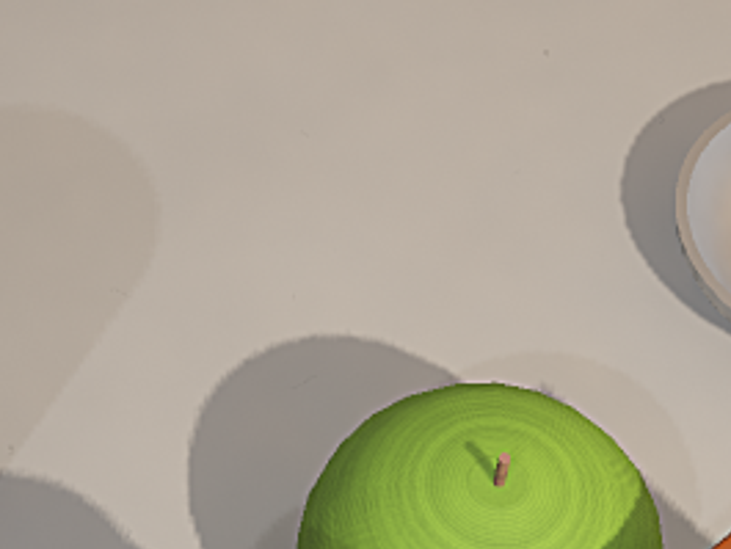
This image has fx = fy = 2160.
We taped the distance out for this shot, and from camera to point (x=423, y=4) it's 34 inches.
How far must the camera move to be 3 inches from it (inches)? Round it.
31
